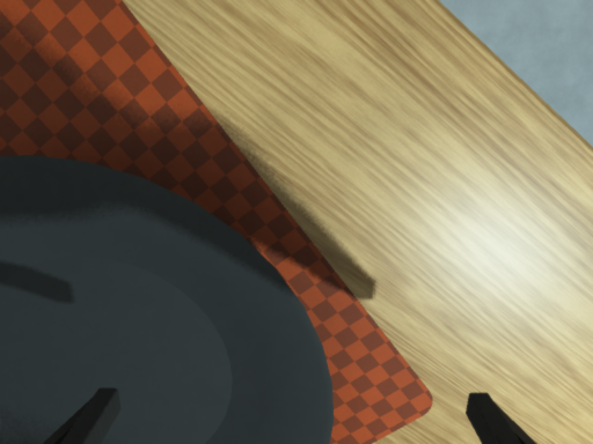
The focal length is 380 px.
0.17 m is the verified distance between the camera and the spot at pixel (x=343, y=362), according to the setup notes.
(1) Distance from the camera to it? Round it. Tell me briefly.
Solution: 0.17 m.
